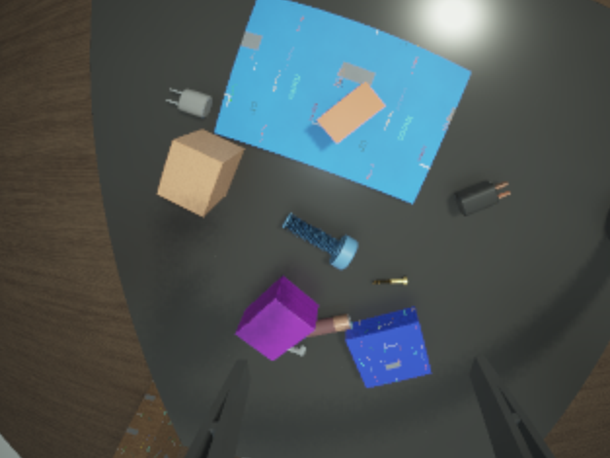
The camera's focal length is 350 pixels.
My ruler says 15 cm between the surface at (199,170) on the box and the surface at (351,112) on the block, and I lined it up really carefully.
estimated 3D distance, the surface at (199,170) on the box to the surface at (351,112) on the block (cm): 15
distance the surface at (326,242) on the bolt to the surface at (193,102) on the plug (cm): 21.1
